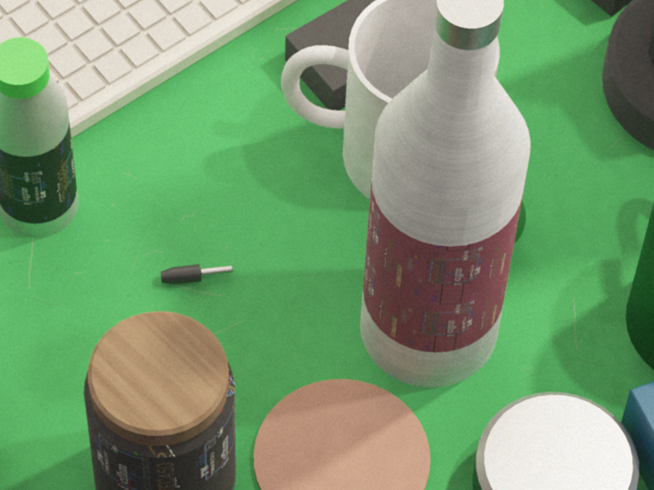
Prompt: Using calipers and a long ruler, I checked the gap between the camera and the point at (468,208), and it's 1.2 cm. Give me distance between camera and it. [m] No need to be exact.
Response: It looks closer to 1.2 m, so I'd double-check that 1.2 cm.

